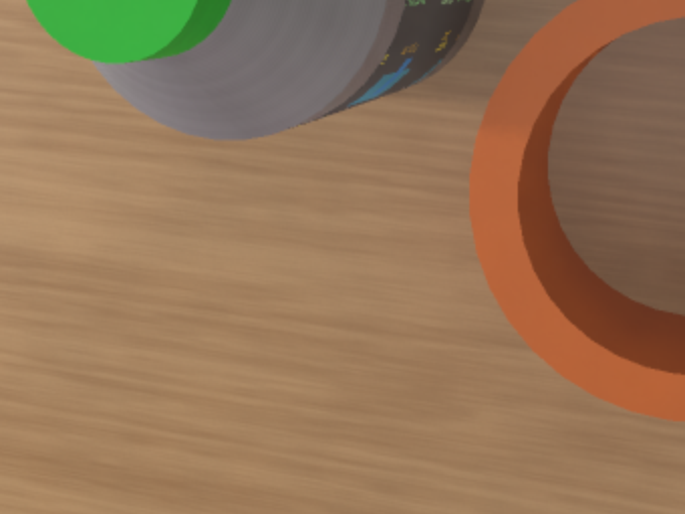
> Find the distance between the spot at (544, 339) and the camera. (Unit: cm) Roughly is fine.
Roughly 26 cm
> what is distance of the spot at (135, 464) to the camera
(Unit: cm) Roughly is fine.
Roughly 35 cm
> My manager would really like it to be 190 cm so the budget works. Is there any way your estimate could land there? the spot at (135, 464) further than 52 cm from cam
No
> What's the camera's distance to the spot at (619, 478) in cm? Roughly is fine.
Roughly 31 cm
